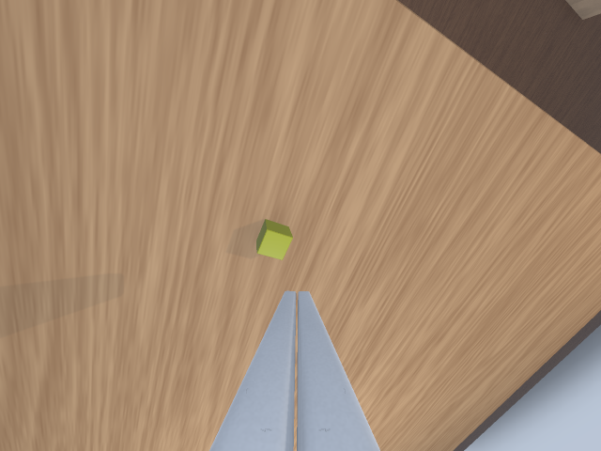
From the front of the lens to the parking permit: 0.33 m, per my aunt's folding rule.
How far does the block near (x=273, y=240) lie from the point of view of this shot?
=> Around 0.167 m.
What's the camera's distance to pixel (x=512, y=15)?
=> Around 0.95 m.
